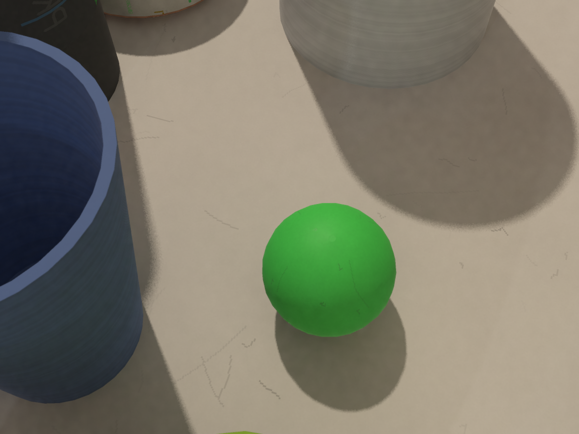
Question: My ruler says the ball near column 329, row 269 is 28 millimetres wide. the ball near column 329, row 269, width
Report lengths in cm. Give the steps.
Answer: Actual size = 2.8 cm (from the question)
So the width is 2.8 cm.
